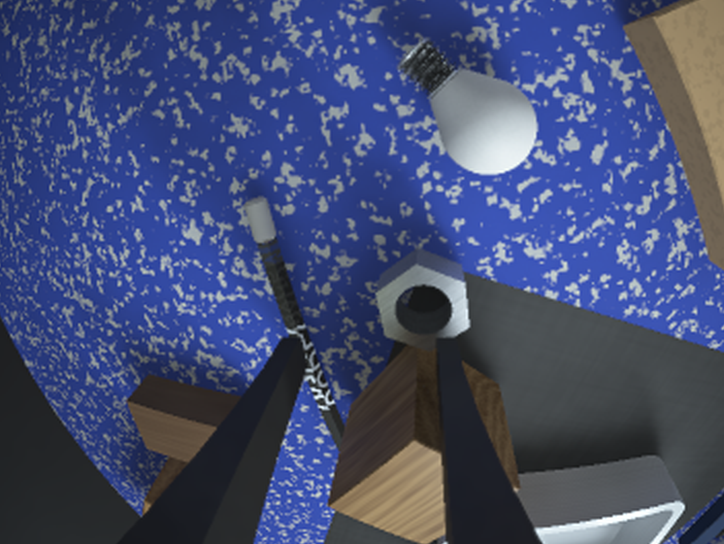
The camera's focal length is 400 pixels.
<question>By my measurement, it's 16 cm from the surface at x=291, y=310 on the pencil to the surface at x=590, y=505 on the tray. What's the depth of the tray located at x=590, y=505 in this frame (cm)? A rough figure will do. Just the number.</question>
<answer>14</answer>
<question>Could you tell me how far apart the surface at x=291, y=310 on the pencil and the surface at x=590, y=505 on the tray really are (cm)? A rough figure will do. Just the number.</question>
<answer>16</answer>
